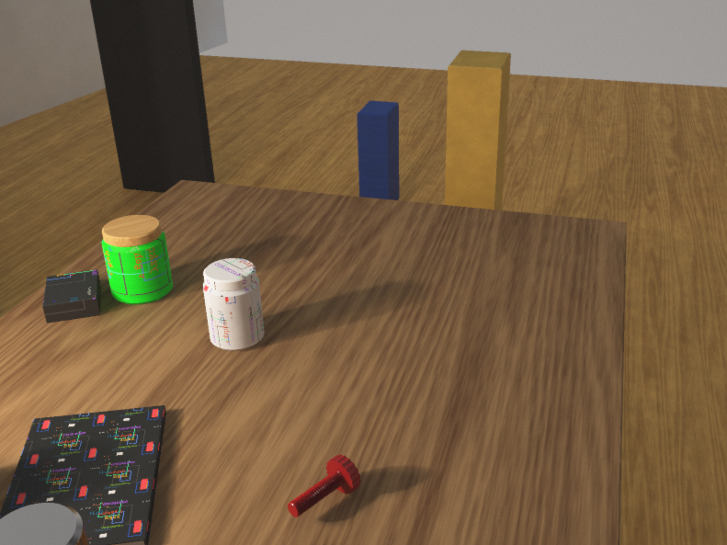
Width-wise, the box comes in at 7.4 cm.
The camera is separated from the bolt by 79.9 cm.
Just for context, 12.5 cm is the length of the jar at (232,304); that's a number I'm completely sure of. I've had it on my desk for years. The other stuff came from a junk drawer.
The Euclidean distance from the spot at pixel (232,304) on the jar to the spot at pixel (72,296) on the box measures 28.4 cm.
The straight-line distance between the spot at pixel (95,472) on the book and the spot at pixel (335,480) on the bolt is 26.6 cm.
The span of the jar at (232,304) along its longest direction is 12.5 cm.
